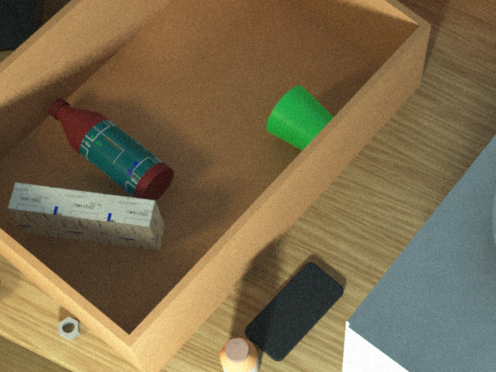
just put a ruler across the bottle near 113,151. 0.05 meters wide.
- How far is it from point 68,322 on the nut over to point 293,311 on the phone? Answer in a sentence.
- A straight line from point 68,322 on the nut to point 293,311 on the phone would be 0.25 meters long.
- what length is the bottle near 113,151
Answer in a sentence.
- The span of the bottle near 113,151 along its longest direction is 0.17 meters.
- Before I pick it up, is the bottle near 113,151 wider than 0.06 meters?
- No.
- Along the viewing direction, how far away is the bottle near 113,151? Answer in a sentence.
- The camera is separated from the bottle near 113,151 by 1.17 meters.
